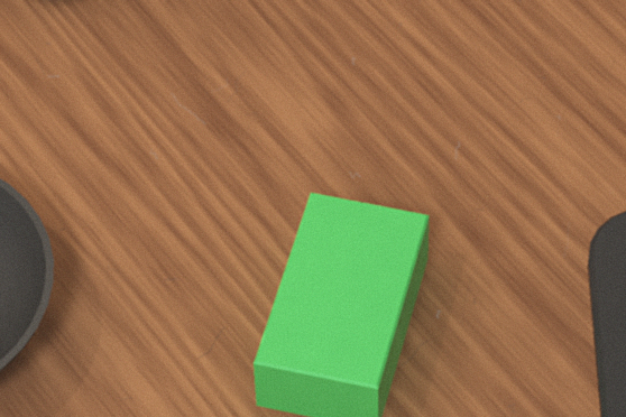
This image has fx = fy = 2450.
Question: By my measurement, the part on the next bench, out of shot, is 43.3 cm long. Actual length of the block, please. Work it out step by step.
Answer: Depth ≈ 96.0 cm
Edge pixels: (310, 416), (372, 204)
Size in pixels = sqrt((372 - 310)^2 + (416 - 204)^2) = 221 px
Real size = depth * size in pixels / focal length = 96.0 * 221 / 2450 = 8.7 cm
